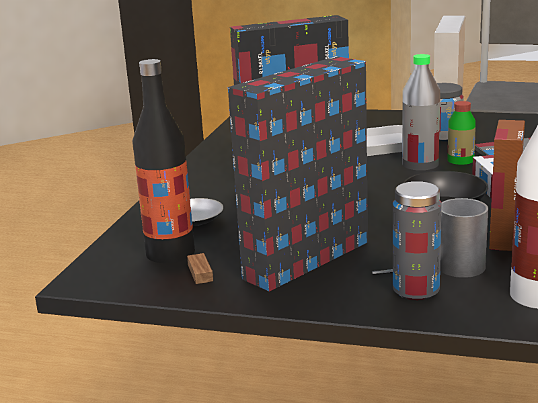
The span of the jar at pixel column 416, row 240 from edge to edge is 6.1 cm.
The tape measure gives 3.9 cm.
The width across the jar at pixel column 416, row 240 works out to 3.9 cm.
